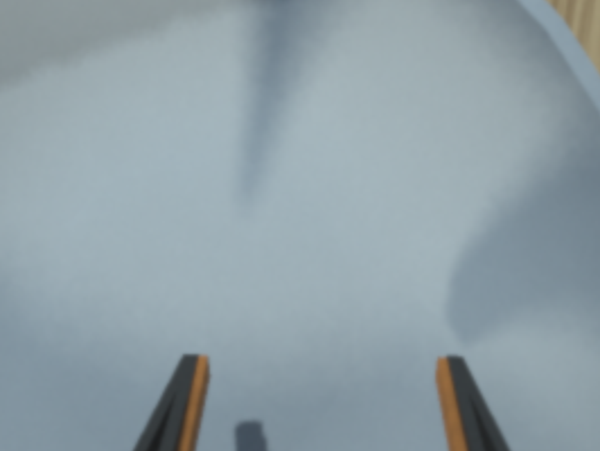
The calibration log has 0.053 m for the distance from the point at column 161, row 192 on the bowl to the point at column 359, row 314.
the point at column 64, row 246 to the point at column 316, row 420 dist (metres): 0.071
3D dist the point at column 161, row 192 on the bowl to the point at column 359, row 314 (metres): 0.053
